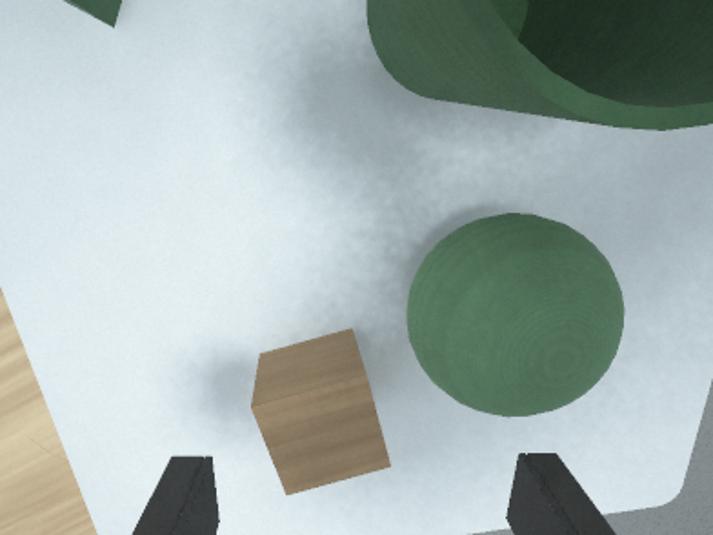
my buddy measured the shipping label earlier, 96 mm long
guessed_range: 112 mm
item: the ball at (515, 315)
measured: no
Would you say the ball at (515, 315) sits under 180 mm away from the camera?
yes
